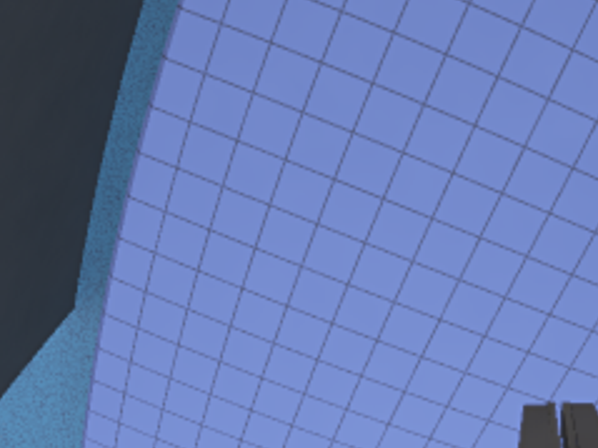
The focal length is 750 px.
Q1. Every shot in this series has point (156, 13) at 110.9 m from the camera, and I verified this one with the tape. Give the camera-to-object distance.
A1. I think there's been a mix-up: it looks like 110.9 centimetres, not 110.9 m.

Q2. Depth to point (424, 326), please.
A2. approx. 19.8 centimetres

